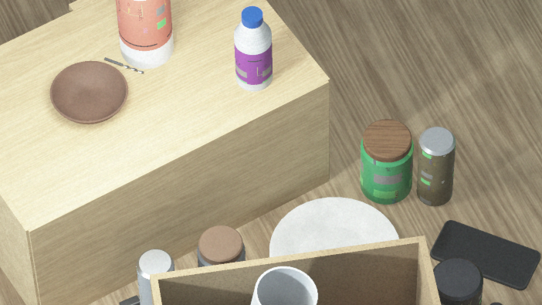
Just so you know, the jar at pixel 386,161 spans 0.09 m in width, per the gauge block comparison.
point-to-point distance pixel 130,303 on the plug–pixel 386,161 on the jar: 0.51 m.
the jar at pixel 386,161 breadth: 0.09 m.
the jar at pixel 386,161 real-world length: 0.16 m.
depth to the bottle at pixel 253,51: 4.44 m.
